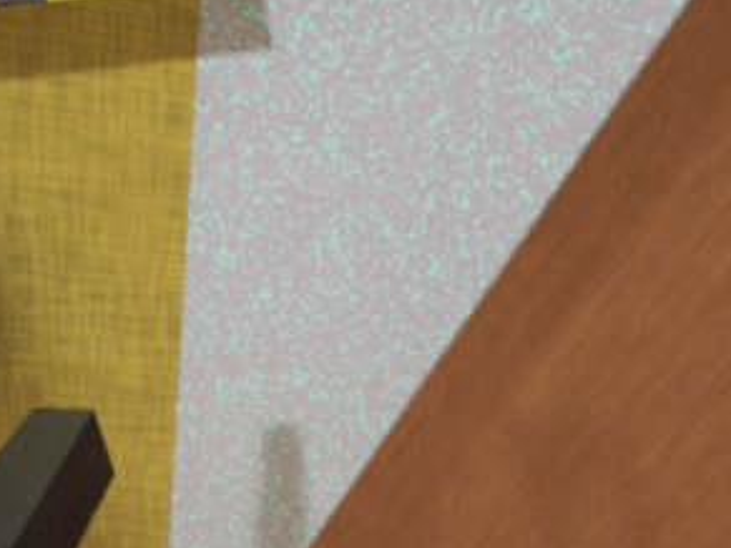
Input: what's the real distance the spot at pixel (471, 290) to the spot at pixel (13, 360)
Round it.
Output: It's about 5 inches.
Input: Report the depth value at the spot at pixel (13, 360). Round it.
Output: It's about 10 inches away.
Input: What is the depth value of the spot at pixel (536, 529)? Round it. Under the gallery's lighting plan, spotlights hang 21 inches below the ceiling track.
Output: Maybe 51 inches.
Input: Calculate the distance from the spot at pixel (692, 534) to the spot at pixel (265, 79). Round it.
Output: I'd say 50 inches.
